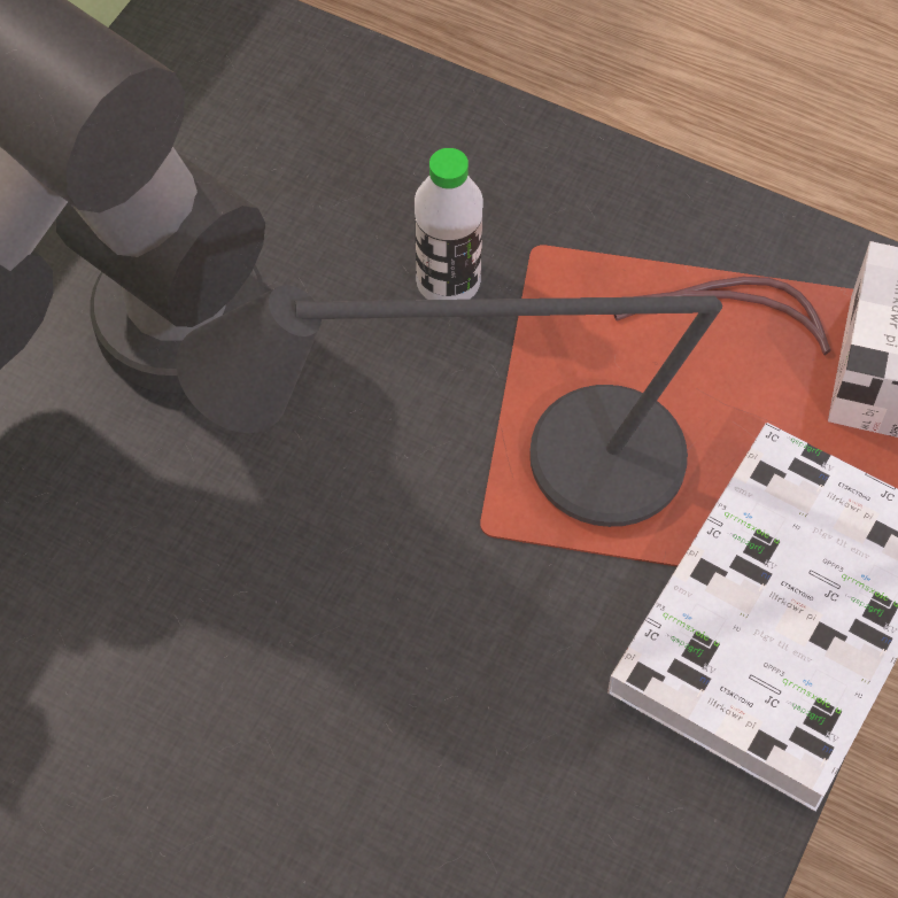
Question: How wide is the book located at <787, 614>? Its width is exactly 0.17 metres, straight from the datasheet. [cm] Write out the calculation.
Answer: True size = 17.0 cm (as stated)
No estimate is needed, so the answer is 17.0 cm.
